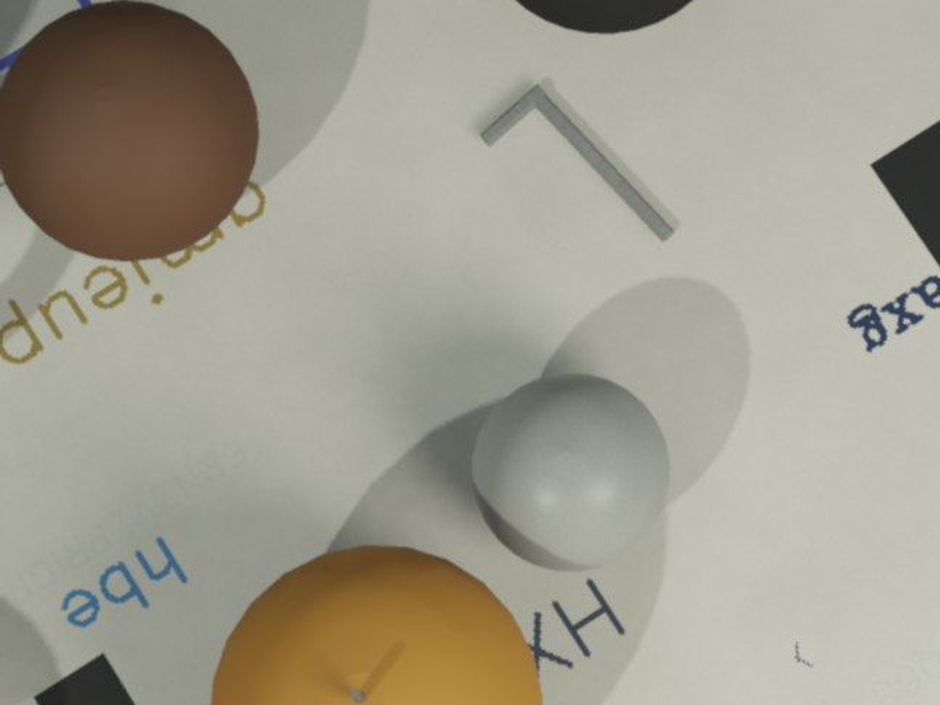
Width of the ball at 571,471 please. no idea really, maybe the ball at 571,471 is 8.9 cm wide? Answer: About 4.2 cm.
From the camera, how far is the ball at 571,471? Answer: About 64.2 cm.
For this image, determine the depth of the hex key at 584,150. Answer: About 69.6 cm.
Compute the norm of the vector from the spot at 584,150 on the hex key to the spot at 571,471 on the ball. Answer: About 8.9 cm.
